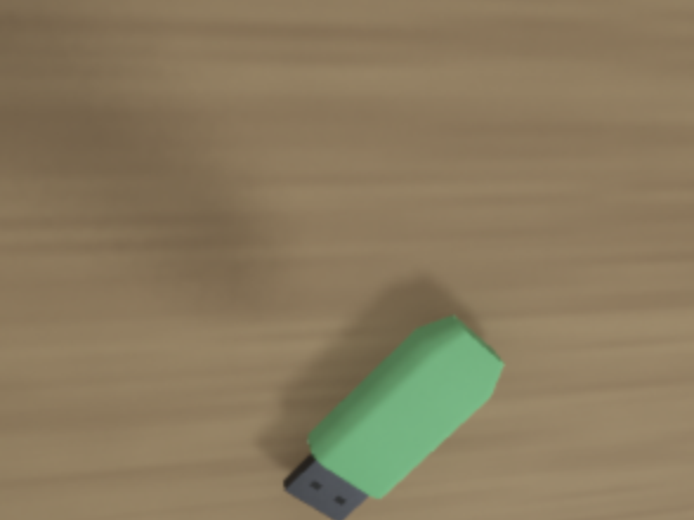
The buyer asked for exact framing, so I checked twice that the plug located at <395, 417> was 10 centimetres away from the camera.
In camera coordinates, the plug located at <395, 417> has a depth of 10 centimetres.
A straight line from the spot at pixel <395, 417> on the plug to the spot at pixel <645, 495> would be 5 centimetres long.
